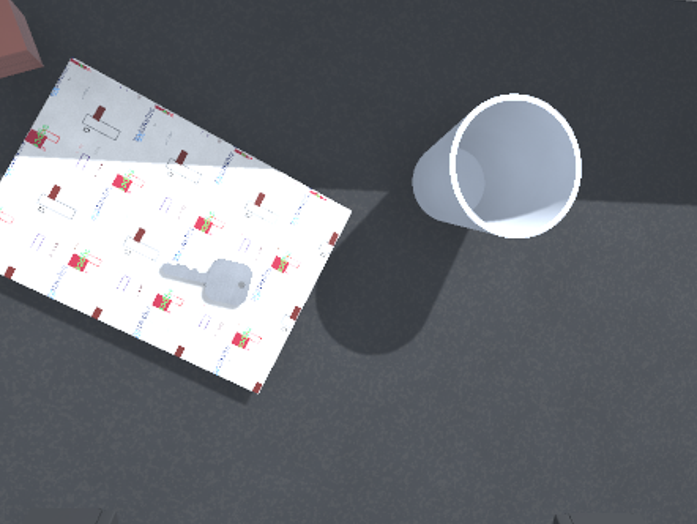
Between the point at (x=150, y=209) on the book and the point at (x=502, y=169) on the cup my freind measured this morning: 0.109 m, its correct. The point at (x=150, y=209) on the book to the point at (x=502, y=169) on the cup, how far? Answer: 0.109 m
